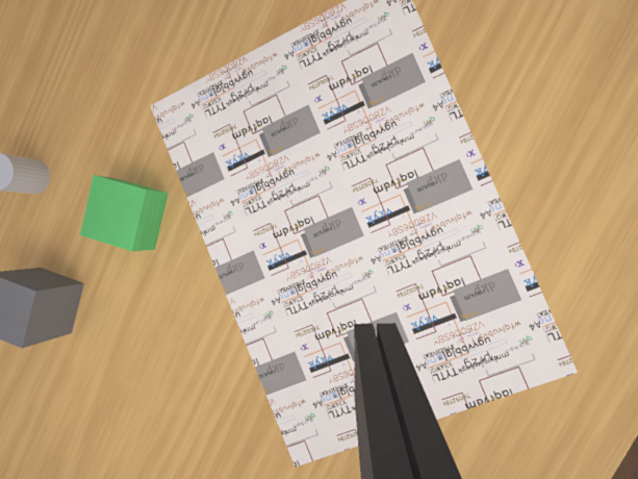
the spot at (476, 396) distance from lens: 27.6 centimetres
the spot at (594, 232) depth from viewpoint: 25.6 centimetres
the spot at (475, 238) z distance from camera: 27.3 centimetres
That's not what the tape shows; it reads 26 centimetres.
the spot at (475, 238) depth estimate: 26 centimetres
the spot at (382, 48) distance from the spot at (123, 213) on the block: 20.9 centimetres
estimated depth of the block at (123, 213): 29 centimetres
